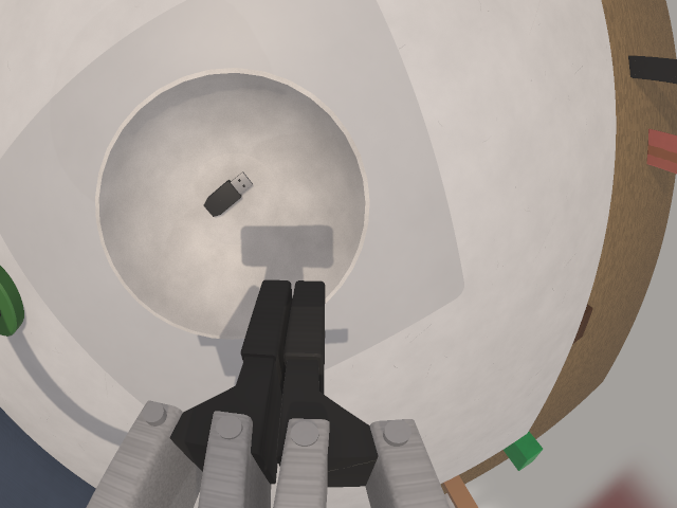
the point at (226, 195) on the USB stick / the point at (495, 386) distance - 53.9 cm.
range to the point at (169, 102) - 13.9 cm.
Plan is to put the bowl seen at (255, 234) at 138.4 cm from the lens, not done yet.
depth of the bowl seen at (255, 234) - 22.8 cm.
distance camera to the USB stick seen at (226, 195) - 20.2 cm.
